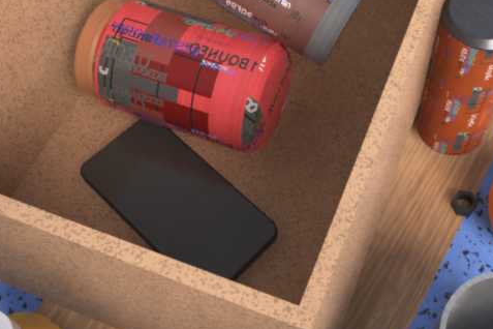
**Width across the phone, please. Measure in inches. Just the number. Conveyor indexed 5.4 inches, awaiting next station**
2.7

